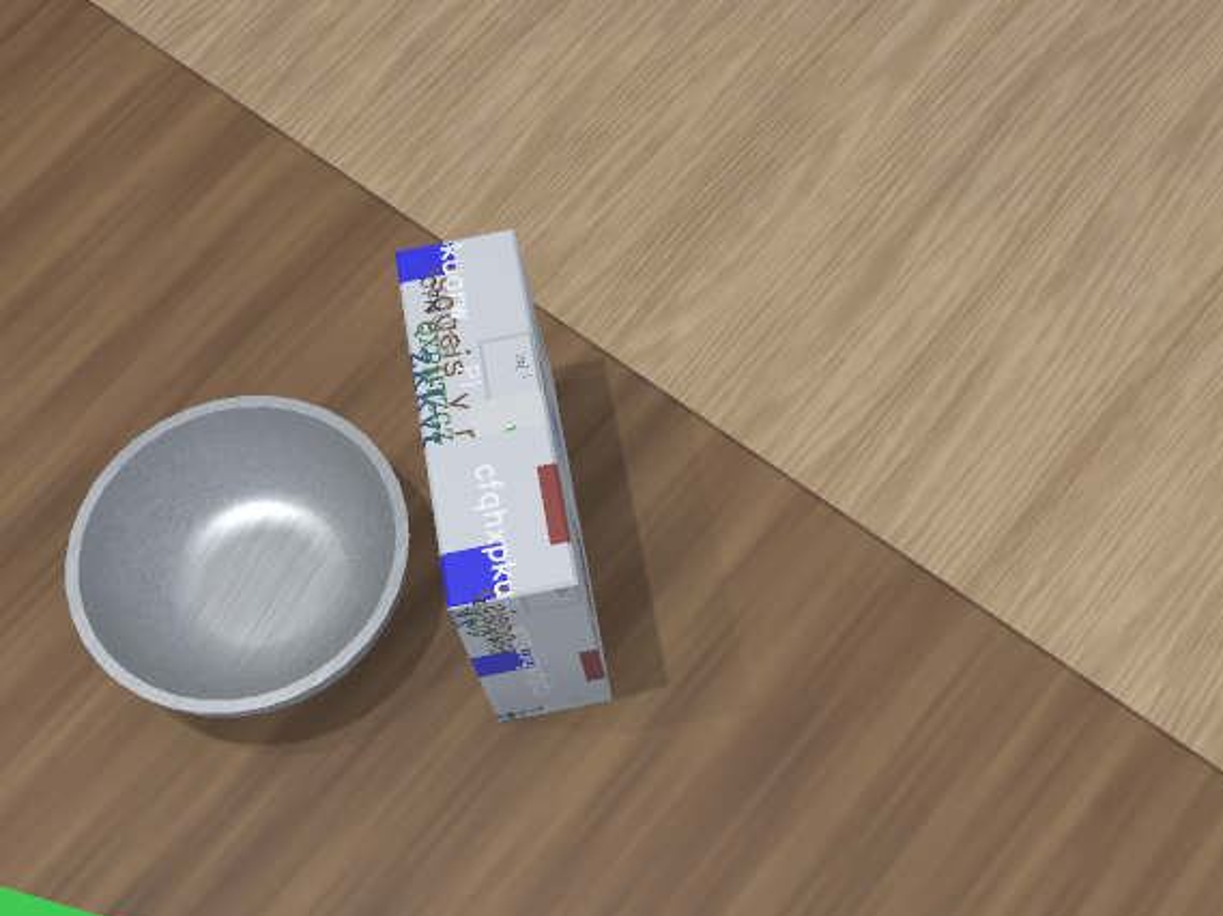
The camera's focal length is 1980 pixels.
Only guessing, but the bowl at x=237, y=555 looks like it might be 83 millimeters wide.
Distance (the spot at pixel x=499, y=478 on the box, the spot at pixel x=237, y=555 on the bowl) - 102 millimeters
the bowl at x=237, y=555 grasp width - 80 millimeters
